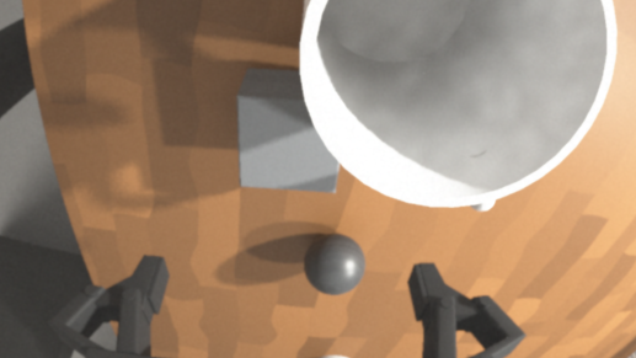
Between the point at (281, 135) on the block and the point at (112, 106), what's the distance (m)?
They're about 0.112 m apart.
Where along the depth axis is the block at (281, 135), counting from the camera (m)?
Somewhere near 0.182 m.
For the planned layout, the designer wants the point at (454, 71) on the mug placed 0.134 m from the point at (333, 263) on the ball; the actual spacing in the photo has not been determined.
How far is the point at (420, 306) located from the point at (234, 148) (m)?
It comes to 0.147 m.
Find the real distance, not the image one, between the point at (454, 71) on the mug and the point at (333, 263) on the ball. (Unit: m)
Somewhere around 0.138 m.
